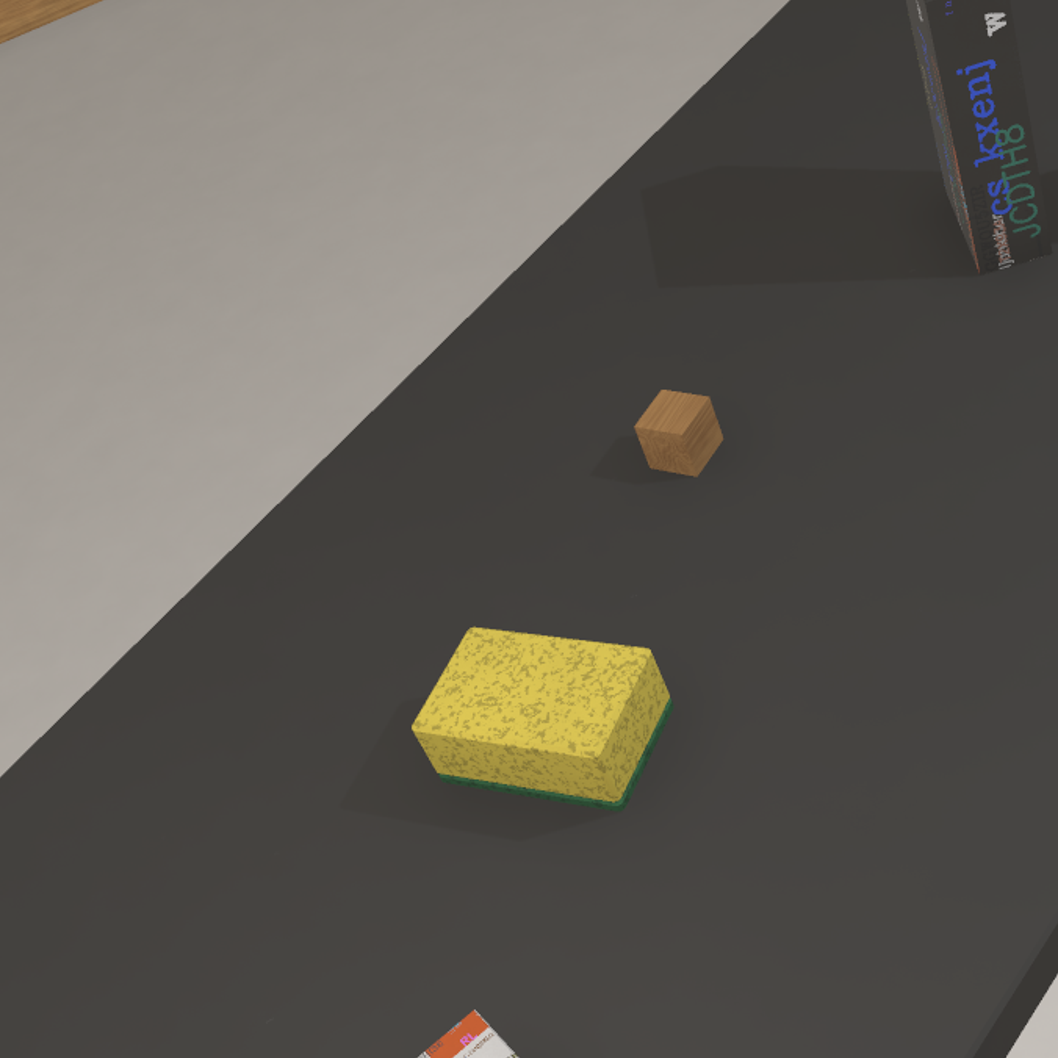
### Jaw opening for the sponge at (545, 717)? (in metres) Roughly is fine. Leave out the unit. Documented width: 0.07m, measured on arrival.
0.07

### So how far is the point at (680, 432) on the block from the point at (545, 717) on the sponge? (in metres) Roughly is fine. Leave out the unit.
0.19

